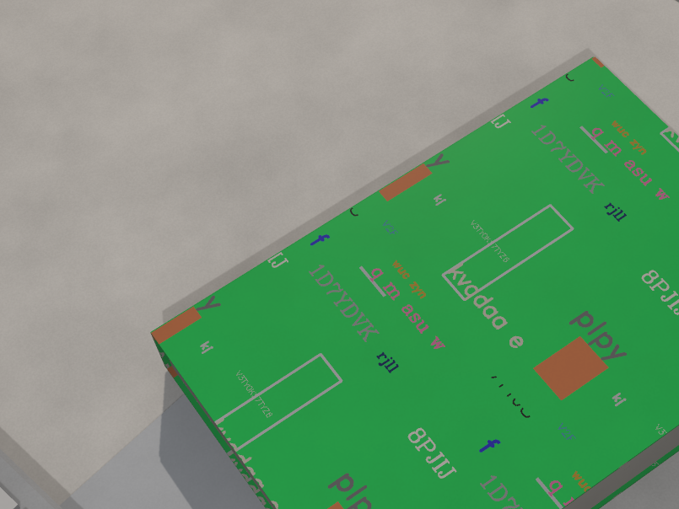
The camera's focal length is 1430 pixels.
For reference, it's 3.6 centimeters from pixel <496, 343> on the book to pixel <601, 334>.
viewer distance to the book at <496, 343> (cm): 48.5
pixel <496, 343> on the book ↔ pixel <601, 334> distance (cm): 3.6
